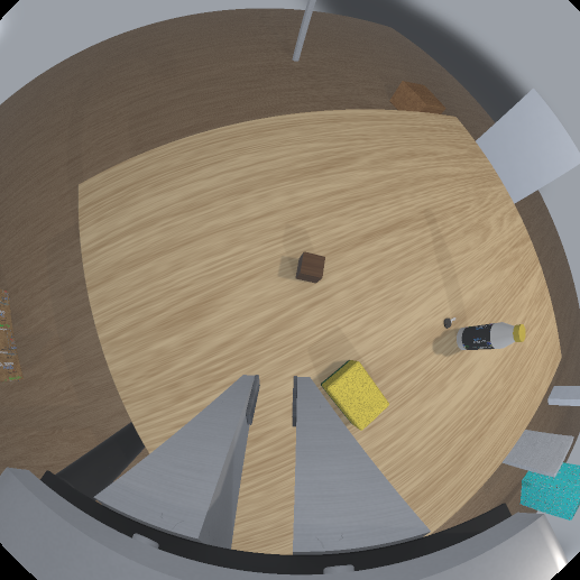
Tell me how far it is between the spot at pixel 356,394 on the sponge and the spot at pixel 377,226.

Close to 29.4 cm.

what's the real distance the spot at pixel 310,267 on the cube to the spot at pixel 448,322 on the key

Roughly 30.5 cm.

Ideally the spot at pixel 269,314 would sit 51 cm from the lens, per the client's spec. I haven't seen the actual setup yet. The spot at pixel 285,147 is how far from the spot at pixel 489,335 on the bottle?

It's about 52.1 cm.

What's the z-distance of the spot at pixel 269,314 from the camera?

Depth: 35.6 cm.

